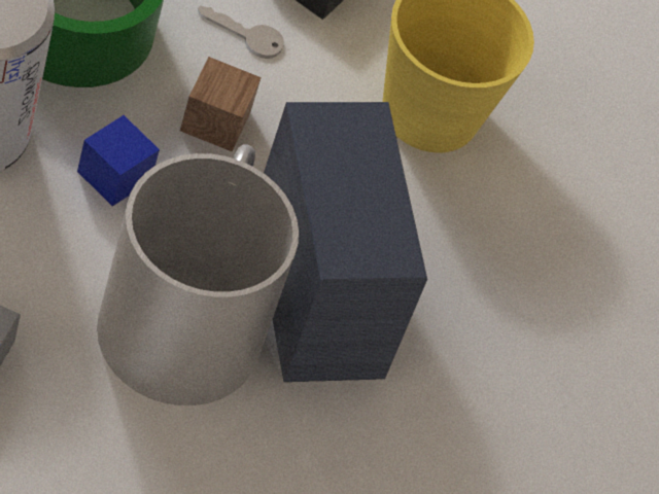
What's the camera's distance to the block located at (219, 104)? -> 1.5 meters
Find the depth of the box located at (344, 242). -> 1.3 meters
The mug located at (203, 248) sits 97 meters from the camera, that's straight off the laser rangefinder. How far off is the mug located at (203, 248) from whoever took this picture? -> That 97 meters doesn't fit this picture. I'd estimate 1.4 meters.
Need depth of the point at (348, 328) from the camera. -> 1.4 meters
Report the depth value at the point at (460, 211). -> 1.5 meters
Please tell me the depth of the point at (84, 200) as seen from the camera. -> 1.4 meters
